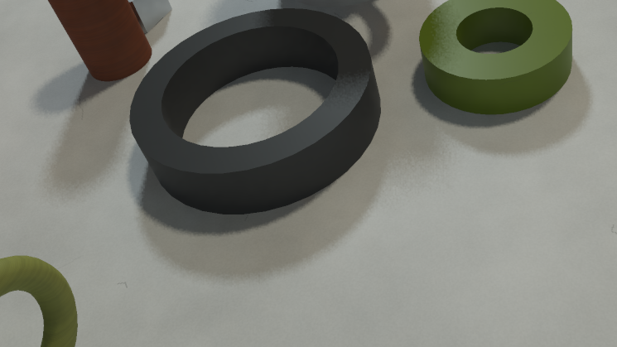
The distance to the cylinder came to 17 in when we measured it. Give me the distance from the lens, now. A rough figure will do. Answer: It's 17 in away.
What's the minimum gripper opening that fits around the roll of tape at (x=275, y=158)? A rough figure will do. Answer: 5 in
